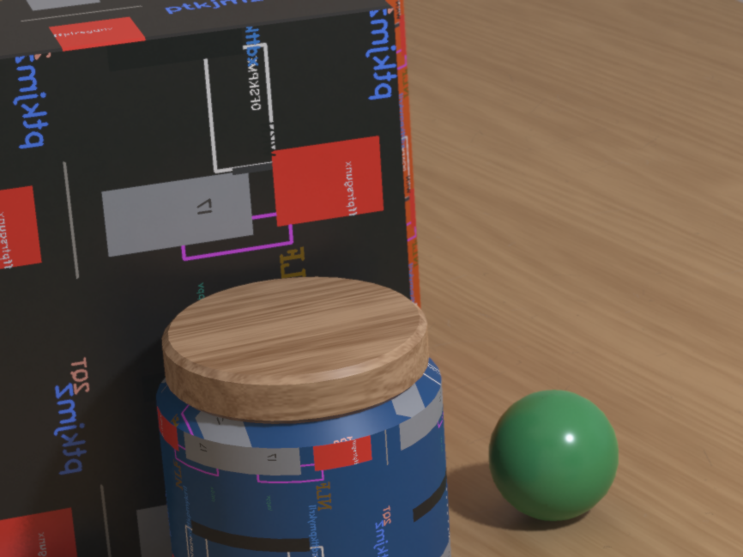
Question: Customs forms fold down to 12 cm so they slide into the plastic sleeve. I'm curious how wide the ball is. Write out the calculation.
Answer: Depth ≈ 84.0 cm
Opposite edges: (488, 455), (618, 455)
Apparent size = 618 - 488 = 130 px
Focal length ≈ 2590 px
Real size = depth * apparent size / focal length = 84.0 * 130 / 2590 = 4.2 cm
